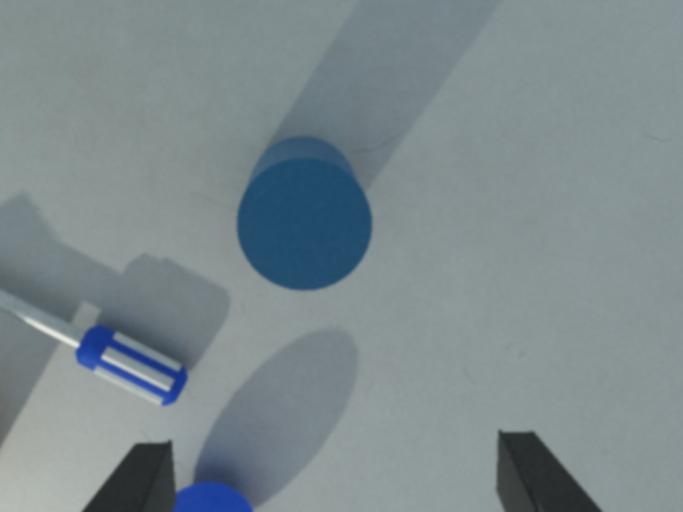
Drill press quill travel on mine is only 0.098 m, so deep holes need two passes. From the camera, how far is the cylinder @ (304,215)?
0.249 m
